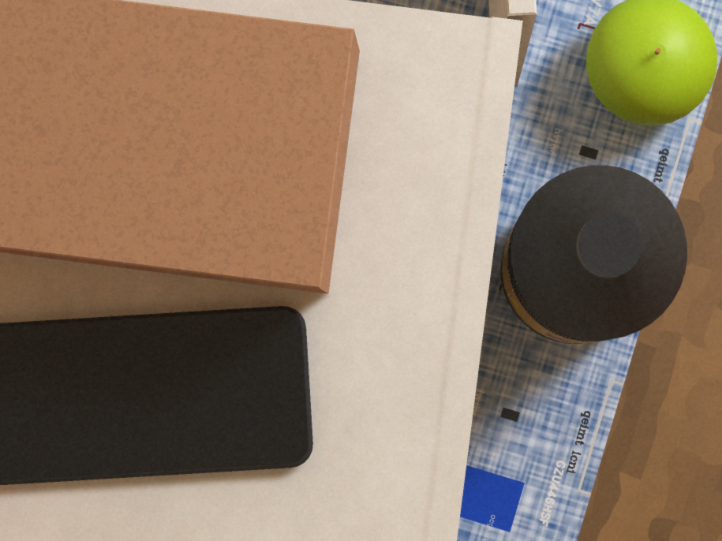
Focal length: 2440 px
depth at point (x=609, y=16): 140.8 cm
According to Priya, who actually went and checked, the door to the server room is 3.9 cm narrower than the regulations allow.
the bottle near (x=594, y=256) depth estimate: 114.3 cm
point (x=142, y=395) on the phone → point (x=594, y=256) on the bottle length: 22.1 cm
